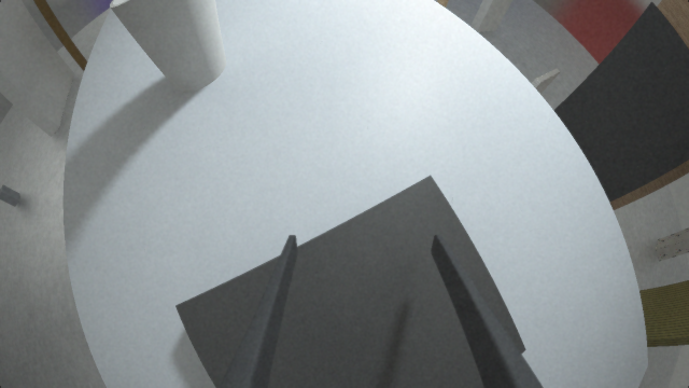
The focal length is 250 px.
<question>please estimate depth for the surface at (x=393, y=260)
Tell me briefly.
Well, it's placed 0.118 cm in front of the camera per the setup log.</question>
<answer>That 0.118 cm doesn't fit this picture. I'd estimate 0.118 metres.</answer>
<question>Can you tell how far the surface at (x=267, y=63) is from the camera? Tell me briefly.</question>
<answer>I'd estimate 0.197 metres.</answer>
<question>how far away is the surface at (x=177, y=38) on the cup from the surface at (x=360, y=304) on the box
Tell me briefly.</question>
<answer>Around 0.211 metres, point to point.</answer>
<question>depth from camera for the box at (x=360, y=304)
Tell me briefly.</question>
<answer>Estimated at 0.11 metres.</answer>
